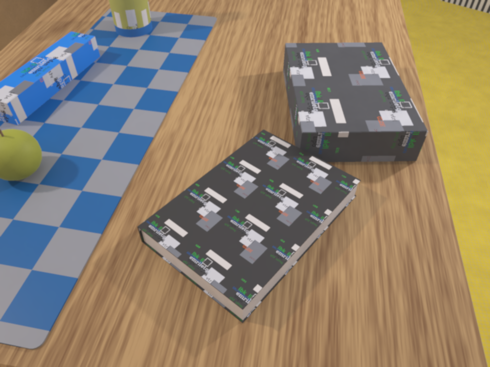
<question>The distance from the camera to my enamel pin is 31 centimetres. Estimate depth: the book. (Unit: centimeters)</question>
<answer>42.1</answer>
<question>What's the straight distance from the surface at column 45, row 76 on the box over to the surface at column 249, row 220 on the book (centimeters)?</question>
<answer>38</answer>
